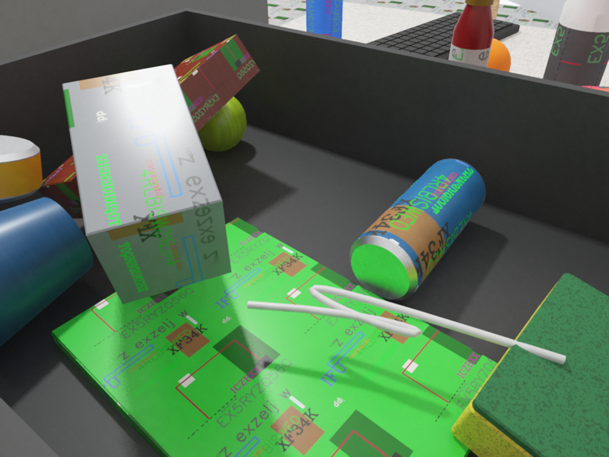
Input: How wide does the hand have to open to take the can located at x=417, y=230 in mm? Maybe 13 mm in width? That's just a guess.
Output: 50 mm
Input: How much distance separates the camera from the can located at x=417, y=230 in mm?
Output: 332 mm
